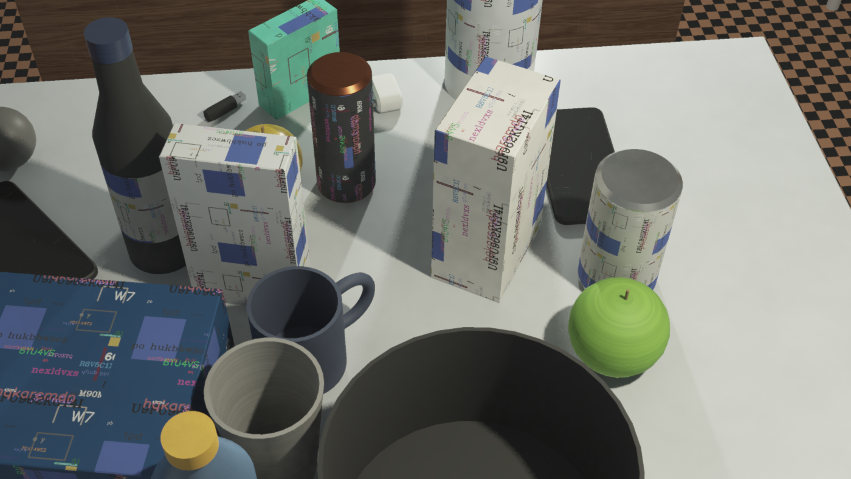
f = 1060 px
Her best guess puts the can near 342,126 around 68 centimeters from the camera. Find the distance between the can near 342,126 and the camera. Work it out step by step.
Physical size ≈ 5.1 cm
Endpoints: (312, 129), (373, 125)
Size in the image = sqrt((373 - 312)^2 + (129 - 125)^2) = 61 px
Distance = focal length * physical size / size in the image = 1060 * 5.1 / 61 = 88.6 cm
